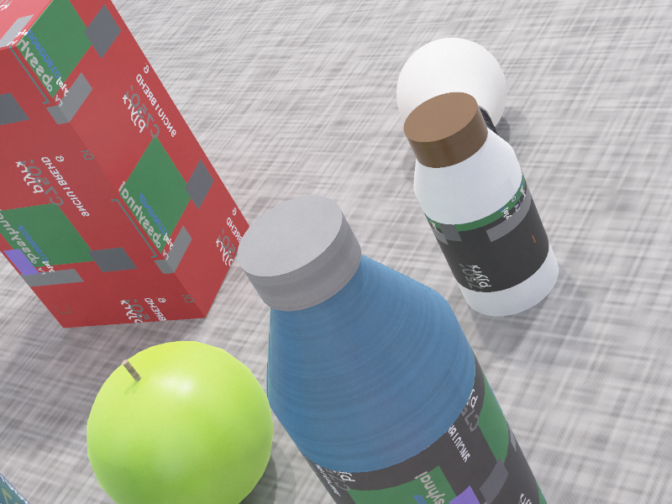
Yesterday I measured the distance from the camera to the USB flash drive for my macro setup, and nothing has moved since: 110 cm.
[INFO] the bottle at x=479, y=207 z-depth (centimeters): 42
